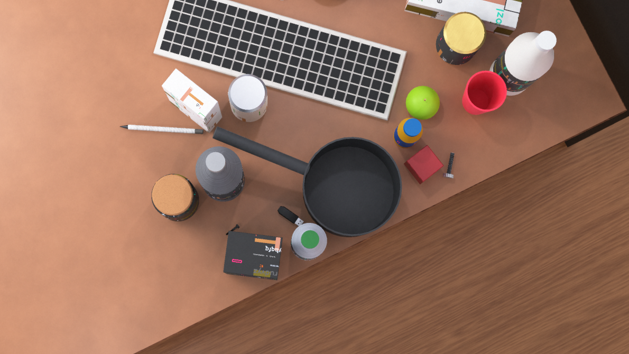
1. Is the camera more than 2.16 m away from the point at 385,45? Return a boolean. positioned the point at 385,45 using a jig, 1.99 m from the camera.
false
